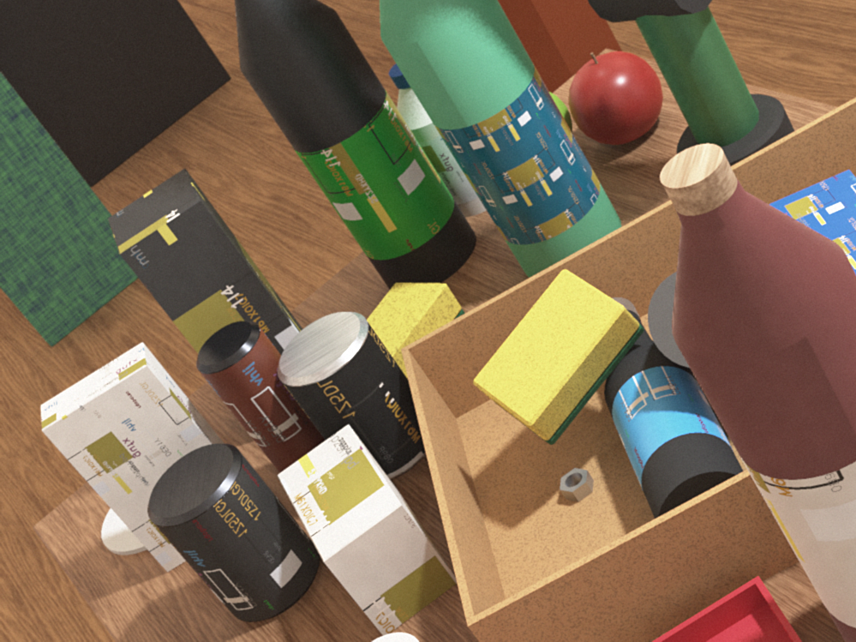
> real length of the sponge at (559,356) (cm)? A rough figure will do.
~10 cm
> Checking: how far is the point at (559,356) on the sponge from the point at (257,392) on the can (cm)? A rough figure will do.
~25 cm
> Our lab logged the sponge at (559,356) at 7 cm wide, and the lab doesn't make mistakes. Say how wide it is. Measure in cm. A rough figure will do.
7 cm
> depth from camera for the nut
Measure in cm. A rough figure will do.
~110 cm
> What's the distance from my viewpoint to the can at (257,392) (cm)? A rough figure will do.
~120 cm
